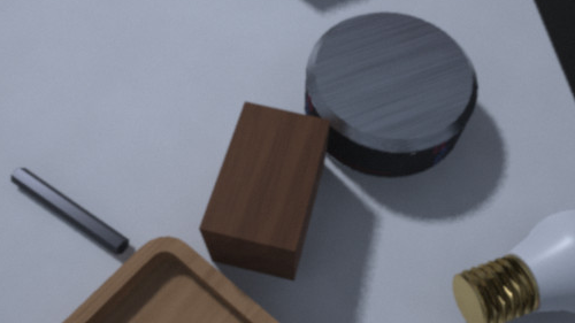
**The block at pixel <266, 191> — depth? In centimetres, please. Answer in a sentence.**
I'd estimate 22.4 centimetres.

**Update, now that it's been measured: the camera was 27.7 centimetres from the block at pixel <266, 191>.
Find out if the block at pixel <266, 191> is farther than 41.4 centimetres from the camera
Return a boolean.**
false

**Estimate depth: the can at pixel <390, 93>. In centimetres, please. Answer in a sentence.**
The depth is 31.6 centimetres.

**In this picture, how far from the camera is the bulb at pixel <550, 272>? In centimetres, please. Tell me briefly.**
26.1 centimetres from the camera.

